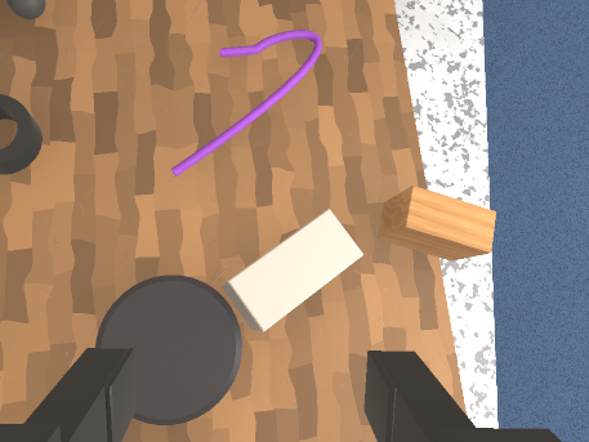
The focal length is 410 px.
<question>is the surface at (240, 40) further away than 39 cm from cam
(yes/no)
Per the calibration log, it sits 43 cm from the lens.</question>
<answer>yes</answer>
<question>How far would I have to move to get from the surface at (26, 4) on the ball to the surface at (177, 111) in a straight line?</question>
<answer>about 16.3 cm</answer>
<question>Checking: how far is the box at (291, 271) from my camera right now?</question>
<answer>about 32 cm</answer>
